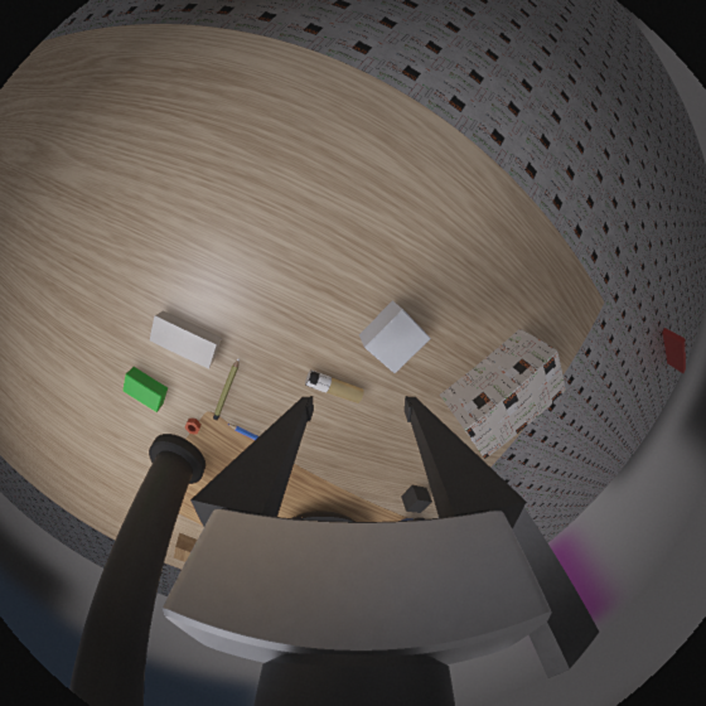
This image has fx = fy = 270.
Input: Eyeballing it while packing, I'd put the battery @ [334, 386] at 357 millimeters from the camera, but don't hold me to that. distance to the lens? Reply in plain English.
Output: The camera is 296 millimeters from the battery @ [334, 386].
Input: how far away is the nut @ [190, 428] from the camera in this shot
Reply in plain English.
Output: The nut @ [190, 428] sits about 308 millimeters away.
